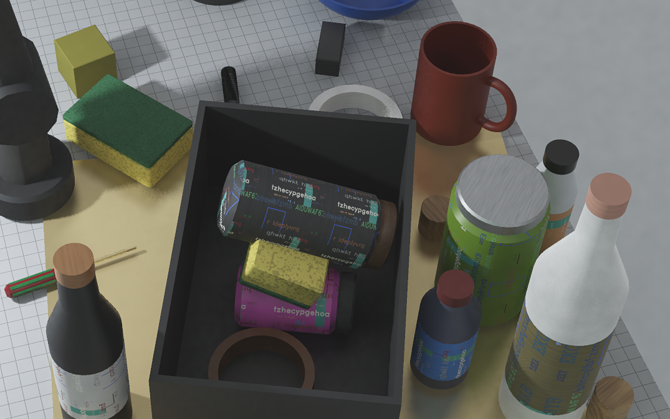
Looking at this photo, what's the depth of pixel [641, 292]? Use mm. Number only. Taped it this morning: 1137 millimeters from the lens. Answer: 1137
